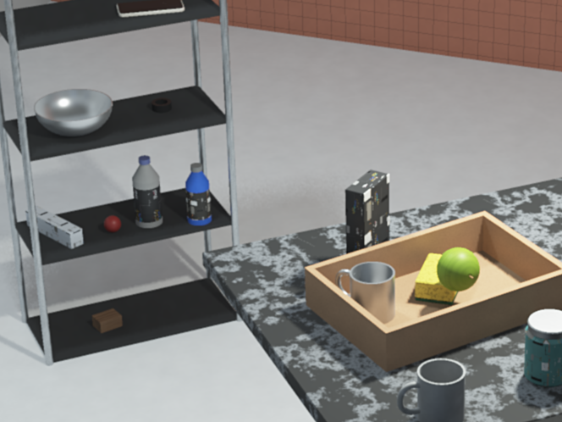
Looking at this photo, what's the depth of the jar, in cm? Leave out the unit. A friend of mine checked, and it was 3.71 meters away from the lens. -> 371
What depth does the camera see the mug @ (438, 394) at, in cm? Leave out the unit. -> 360
